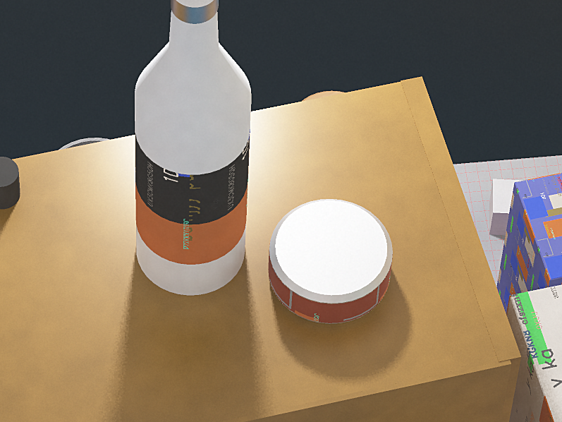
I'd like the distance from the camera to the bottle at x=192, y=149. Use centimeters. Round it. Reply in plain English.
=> Relative to the camera, the bottle at x=192, y=149 sits at a depth of 205 centimetres.
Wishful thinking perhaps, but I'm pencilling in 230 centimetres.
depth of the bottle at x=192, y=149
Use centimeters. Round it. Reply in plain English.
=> The bottle at x=192, y=149 is at a depth of 205 centimetres.
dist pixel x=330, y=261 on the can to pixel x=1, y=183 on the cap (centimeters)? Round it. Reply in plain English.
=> Measured point to point, pixel x=330, y=261 on the can and pixel x=1, y=183 on the cap are 24 centimetres apart.
